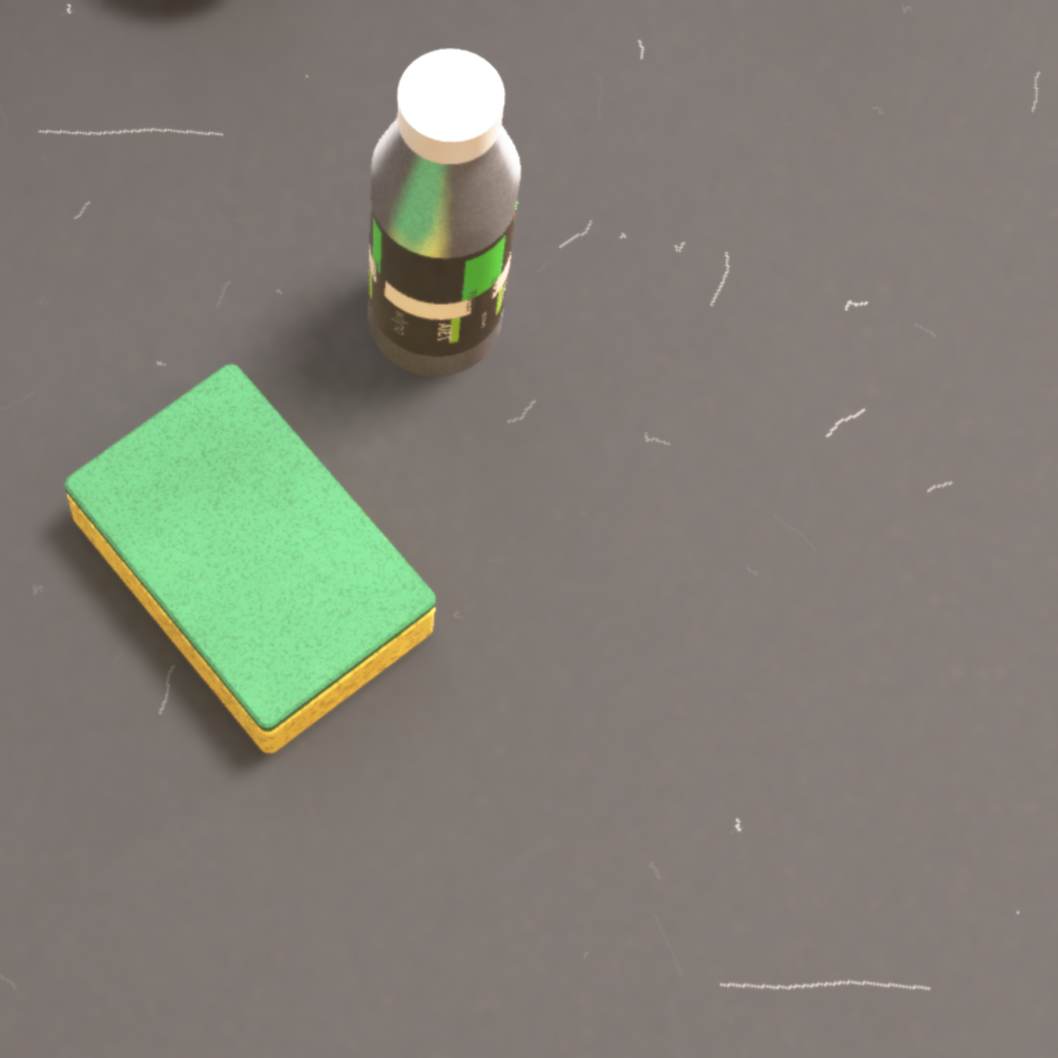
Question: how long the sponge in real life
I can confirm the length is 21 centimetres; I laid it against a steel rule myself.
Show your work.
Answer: Physical size ≈ 21.0 cm (given)
Answer: 21.0 cm
